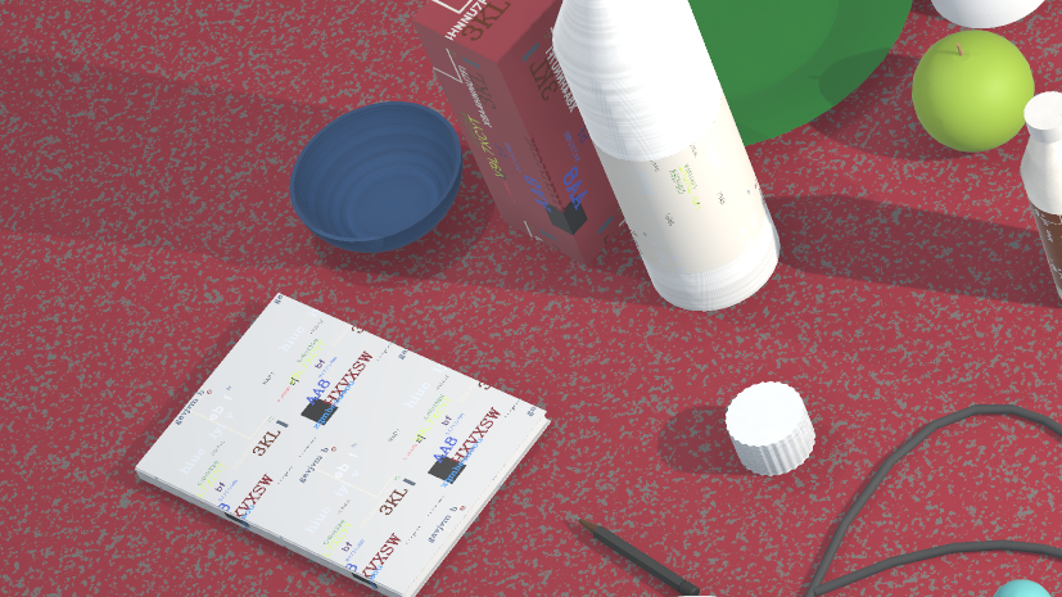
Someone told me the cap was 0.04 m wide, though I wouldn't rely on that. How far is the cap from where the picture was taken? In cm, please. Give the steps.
Actual size ≈ 5.0 cm
Endpoints: (733, 444), (806, 413)
Size in the image = √((806 − 733)² + (444 − 413)²) = 79 px
Focal length ≈ 4790 px
Depth = focal length × actual size / size in the image = 4790 × 5.0 / 79 = 303.2 cm
